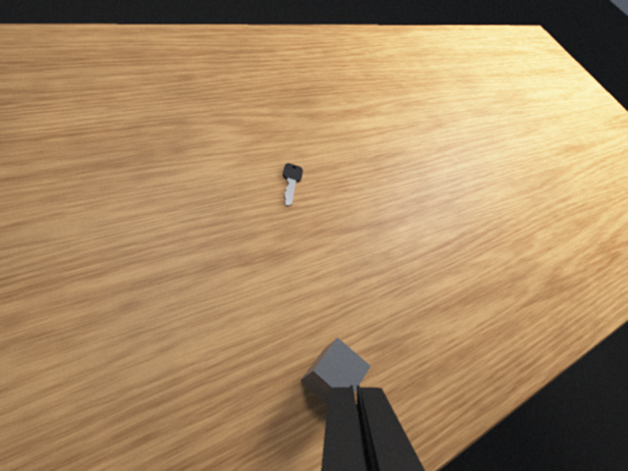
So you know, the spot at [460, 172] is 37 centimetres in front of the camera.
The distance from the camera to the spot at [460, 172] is 37 centimetres.
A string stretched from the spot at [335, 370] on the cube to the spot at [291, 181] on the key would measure 14.5 centimetres.
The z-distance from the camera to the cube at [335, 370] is 20.9 centimetres.
